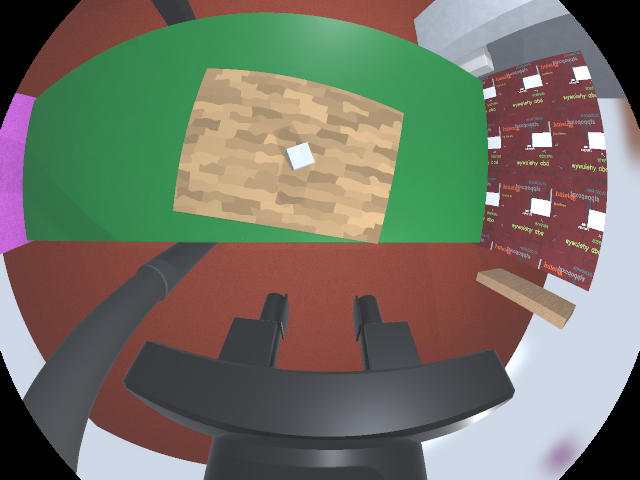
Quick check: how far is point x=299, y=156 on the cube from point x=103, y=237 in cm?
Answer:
50.4 cm
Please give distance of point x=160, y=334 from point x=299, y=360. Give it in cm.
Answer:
106.2 cm
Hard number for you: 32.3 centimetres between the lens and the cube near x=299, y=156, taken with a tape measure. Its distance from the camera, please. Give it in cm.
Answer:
32.3 cm
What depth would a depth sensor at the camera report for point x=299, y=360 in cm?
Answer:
131.7 cm
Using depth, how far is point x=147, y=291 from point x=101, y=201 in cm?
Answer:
25.4 cm
